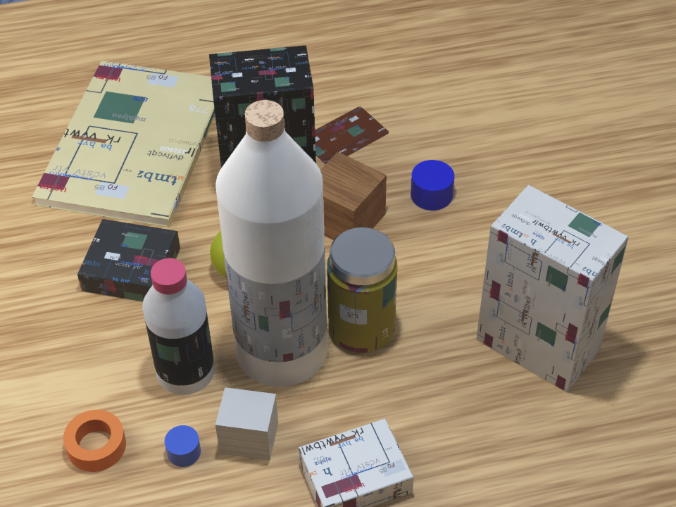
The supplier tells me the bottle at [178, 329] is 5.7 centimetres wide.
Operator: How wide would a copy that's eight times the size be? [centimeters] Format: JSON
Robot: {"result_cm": 45.6}
